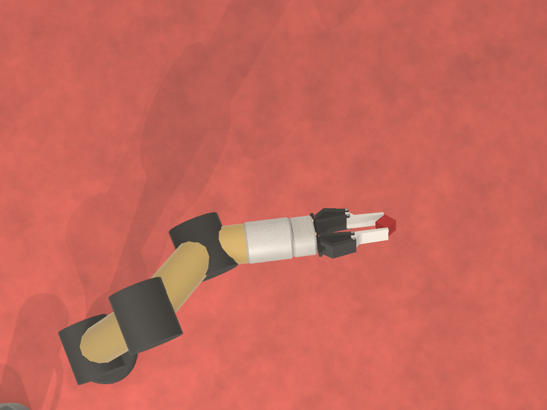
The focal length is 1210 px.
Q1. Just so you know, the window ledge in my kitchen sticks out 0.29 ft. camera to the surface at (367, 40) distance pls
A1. 7.5 ft

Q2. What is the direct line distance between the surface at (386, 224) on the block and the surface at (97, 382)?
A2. 2 ft

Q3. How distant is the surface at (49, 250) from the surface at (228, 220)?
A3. 1.1 ft

